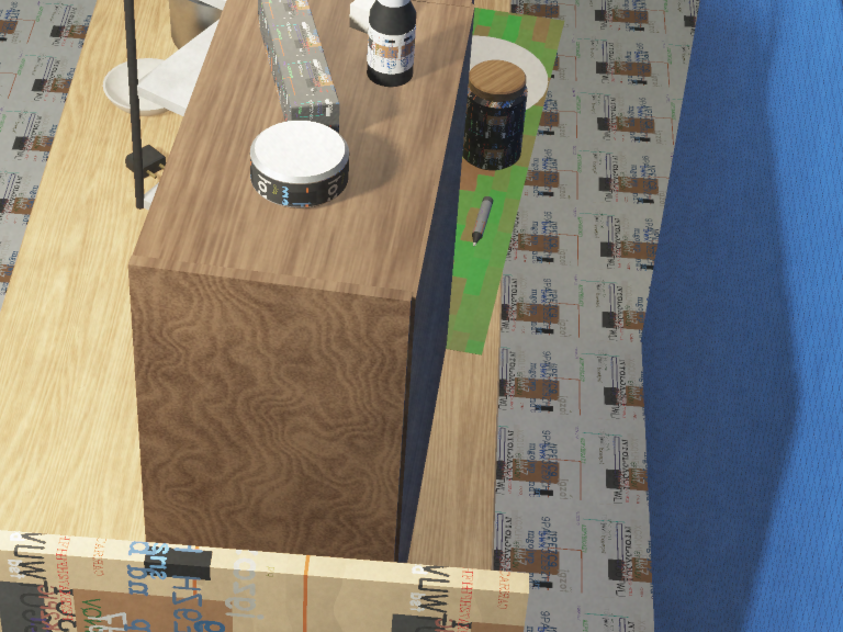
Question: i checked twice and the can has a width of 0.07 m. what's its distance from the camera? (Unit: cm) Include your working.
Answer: Real span ~ 7.0 cm (as stated)
Edge pixels: (250, 164), (348, 164)
Span in pixels = 348 - 250 = 98 px
Focal length ~ 1970 px
Distance from the camera = focal length * real span / span in pixels = 1970 * 7.0 / 98 = 140.7 cm
